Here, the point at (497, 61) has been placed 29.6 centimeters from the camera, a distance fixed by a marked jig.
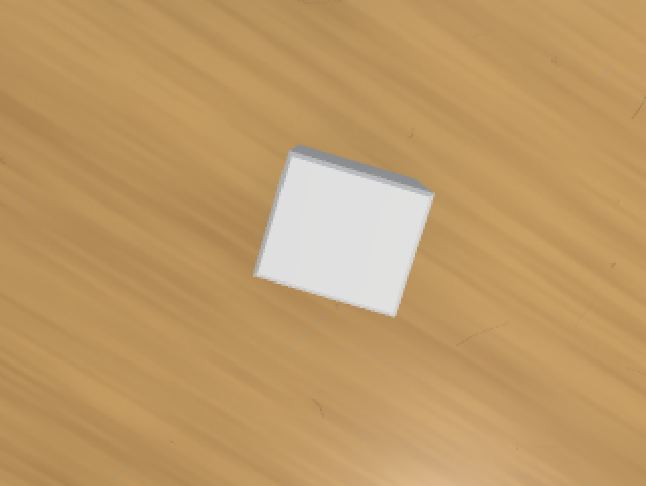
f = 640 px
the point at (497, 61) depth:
29.6 centimeters
